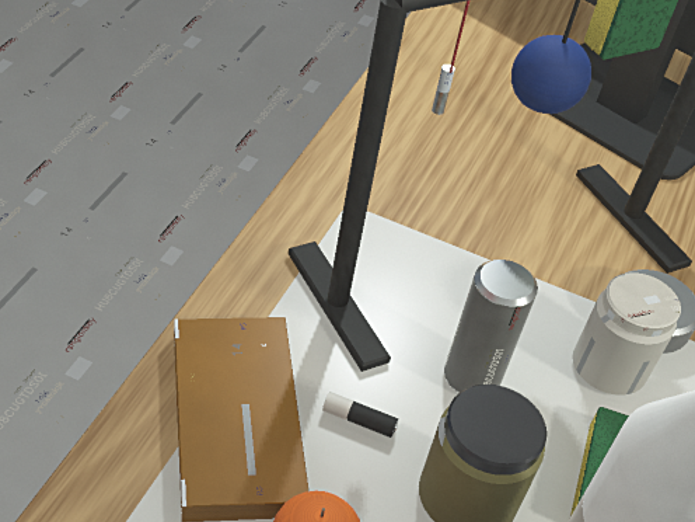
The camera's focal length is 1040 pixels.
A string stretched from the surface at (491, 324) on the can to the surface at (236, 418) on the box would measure 23 cm.
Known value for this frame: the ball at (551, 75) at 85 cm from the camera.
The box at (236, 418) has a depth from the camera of 84 cm.
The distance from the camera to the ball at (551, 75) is 85 cm.
